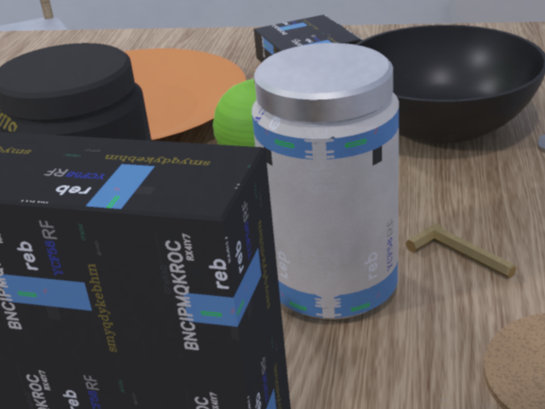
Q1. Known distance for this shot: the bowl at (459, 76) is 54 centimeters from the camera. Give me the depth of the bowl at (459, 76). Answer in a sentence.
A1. That's 54 centimeters.

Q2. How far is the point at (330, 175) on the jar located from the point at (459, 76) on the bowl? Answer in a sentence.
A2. It comes to 26.1 centimeters.

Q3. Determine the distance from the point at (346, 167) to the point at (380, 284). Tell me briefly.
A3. Straight line: 6.5 centimeters.

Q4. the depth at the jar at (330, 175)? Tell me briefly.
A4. 31.2 centimeters.

